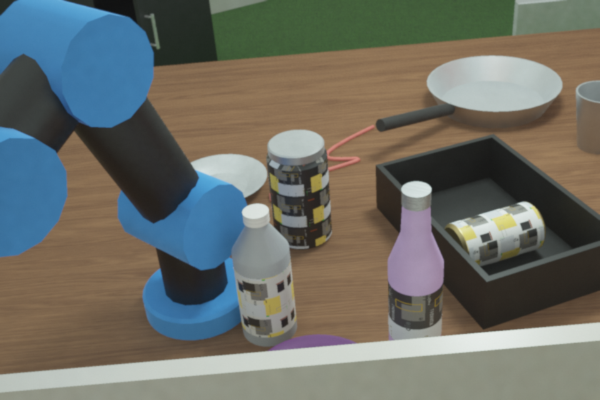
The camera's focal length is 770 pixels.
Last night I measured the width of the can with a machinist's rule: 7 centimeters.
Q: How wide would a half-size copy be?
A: 3.5 centimeters
